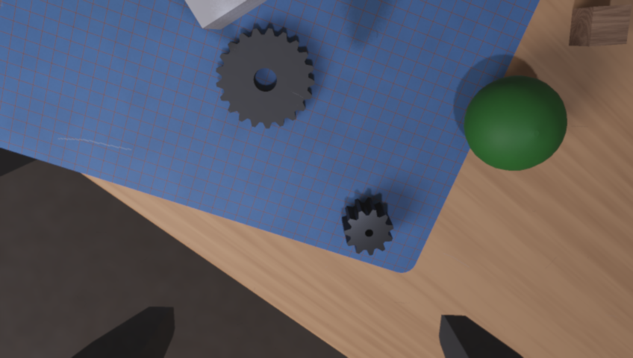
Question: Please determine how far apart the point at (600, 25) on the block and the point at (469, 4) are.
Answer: It comes to 7 cm.

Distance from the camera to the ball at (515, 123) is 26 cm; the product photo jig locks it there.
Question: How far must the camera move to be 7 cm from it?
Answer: Going by the figure you gave, it's 19 cm.

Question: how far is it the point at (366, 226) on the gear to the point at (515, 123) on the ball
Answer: I get 12 cm.

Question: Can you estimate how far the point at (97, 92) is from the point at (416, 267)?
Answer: 26 cm

